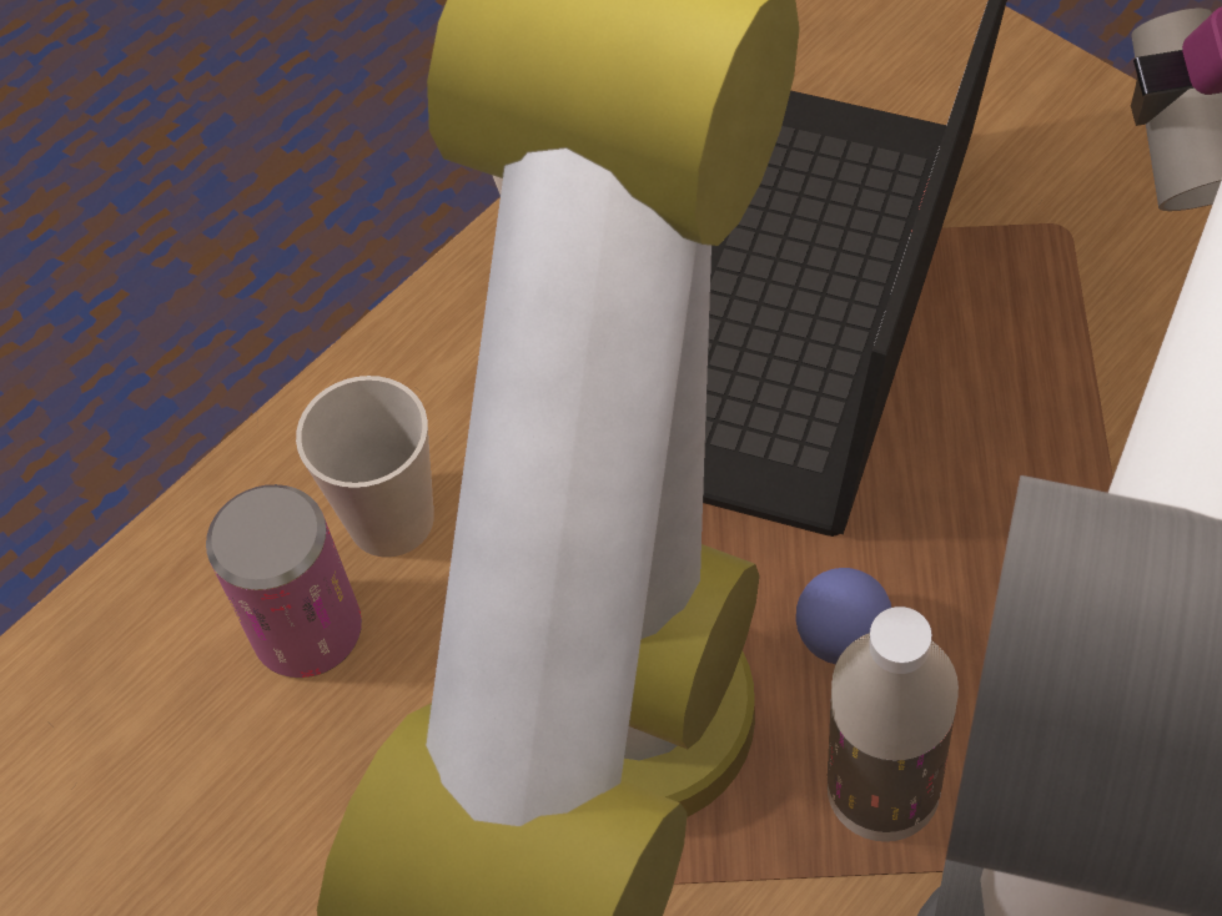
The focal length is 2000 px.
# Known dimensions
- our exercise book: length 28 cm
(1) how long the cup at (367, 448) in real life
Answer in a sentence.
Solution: The overall length of the cup at (367, 448) works out to 11.2 cm.
